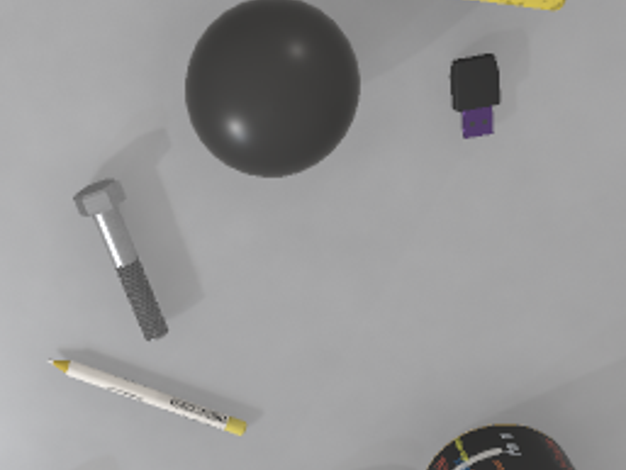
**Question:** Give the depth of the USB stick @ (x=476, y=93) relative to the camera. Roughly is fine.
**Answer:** Approximately 17 inches

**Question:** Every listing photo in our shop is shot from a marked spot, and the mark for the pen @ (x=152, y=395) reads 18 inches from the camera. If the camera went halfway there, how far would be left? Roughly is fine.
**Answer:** 9 inches

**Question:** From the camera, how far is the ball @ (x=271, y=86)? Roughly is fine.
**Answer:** Approximately 14 inches

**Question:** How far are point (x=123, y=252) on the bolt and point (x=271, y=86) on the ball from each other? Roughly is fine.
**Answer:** Approximately 4 inches

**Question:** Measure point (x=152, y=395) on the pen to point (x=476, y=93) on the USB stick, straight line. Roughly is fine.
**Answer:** Approximately 8 inches

